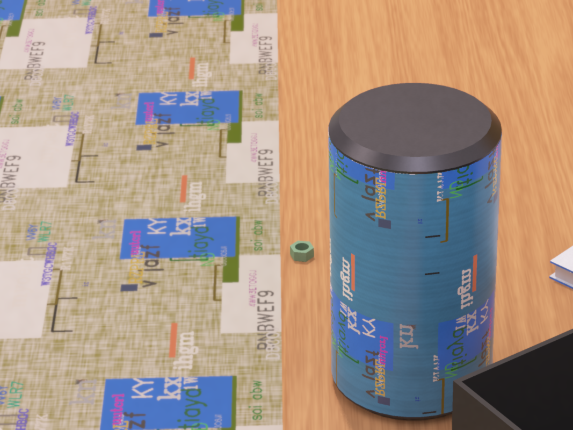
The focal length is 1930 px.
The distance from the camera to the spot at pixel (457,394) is 67cm.
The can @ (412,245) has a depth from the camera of 72cm.
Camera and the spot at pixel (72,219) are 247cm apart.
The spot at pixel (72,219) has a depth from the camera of 247cm.
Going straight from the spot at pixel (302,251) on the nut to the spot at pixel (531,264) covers 10cm.
